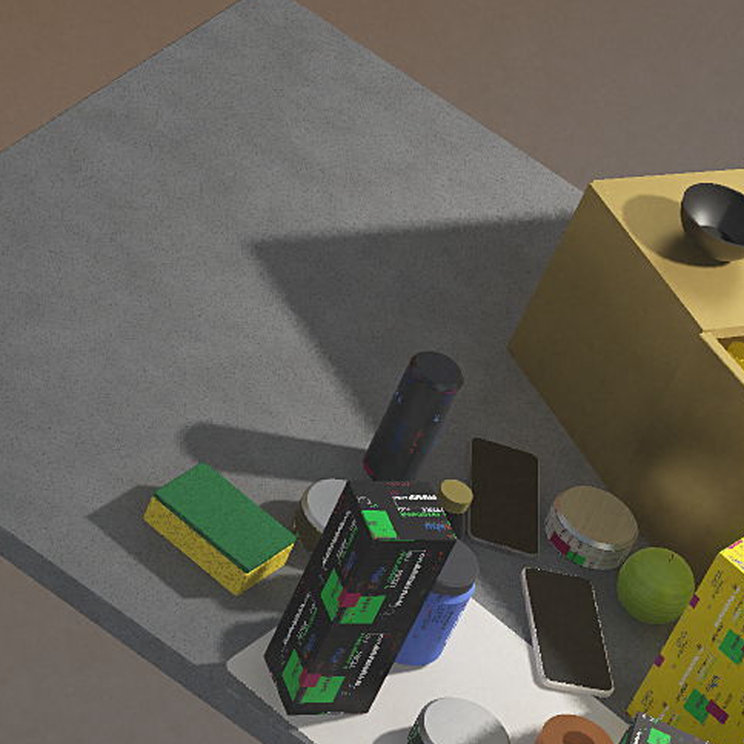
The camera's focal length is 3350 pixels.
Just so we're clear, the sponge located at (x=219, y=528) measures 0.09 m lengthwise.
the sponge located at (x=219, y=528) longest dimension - 0.09 m
